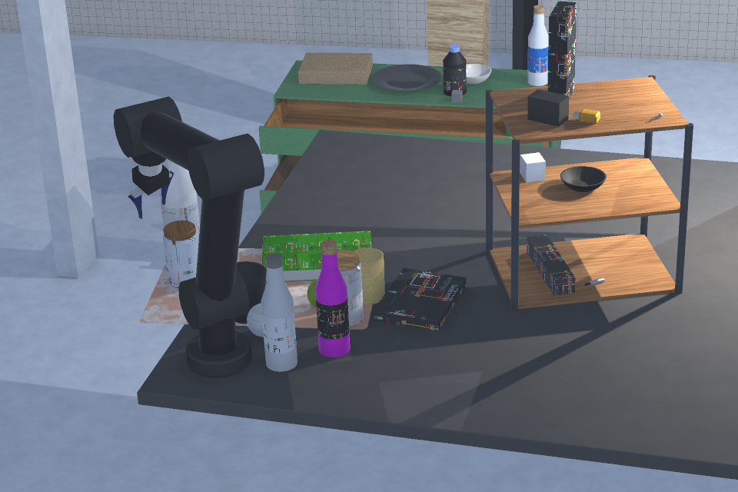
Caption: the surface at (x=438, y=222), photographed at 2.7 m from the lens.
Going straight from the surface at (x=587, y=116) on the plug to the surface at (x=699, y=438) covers 0.5 m.
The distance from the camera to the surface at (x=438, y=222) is 2.7 m.
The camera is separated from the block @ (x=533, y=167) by 2.5 m.
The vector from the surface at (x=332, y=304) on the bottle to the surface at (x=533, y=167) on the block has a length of 0.4 m.
